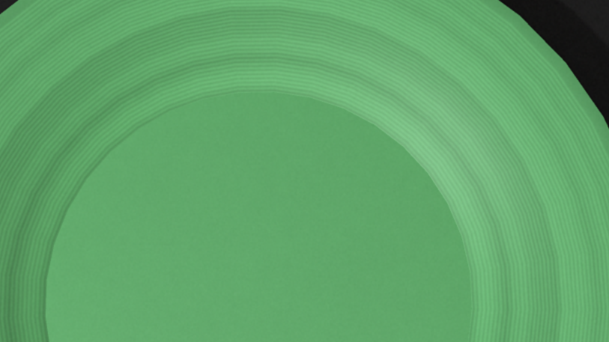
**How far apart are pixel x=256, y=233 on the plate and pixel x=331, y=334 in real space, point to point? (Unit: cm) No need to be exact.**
3 cm.

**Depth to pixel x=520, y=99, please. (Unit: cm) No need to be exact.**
28 cm.

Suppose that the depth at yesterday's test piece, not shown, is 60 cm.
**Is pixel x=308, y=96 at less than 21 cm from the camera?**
No.

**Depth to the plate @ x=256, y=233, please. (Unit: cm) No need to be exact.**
29 cm.

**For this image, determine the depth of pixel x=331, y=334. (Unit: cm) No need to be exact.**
28 cm.

